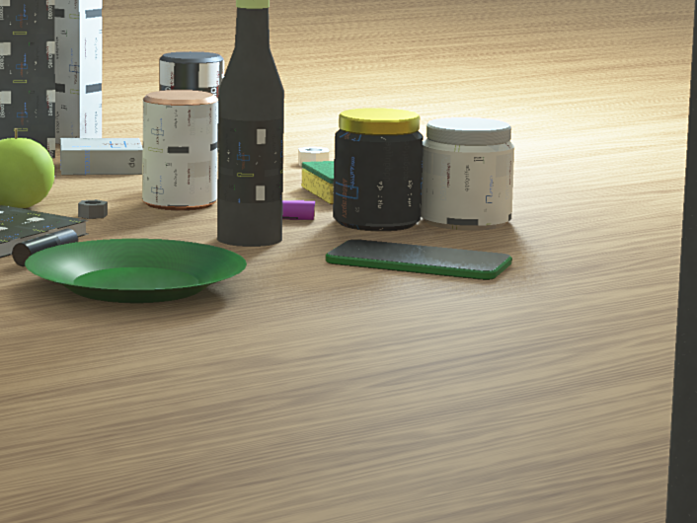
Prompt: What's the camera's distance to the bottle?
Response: 1.72 meters

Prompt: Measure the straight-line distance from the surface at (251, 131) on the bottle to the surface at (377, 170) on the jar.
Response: 0.14 meters

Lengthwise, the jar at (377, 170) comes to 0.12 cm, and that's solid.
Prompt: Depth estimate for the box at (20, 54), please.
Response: 2.14 meters

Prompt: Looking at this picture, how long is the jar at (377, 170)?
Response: I think there's been a mix-up: it looks like 0.12 meters, not 0.12 cm.

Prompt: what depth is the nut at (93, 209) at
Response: 1.85 meters

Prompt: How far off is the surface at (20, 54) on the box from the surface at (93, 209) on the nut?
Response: 0.35 meters

